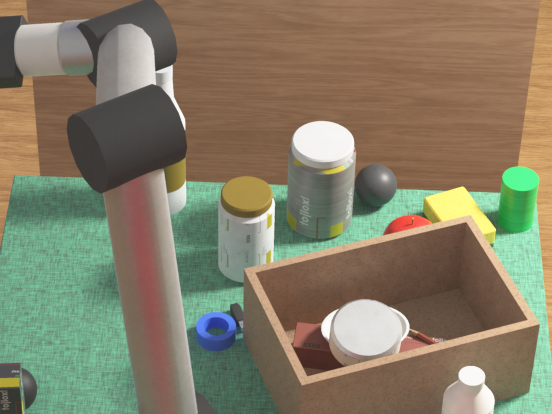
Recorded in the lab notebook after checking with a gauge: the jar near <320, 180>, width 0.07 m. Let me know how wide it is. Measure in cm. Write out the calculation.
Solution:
Physical size = 7.0 cm (from the question)
So the width is 7.0 cm.
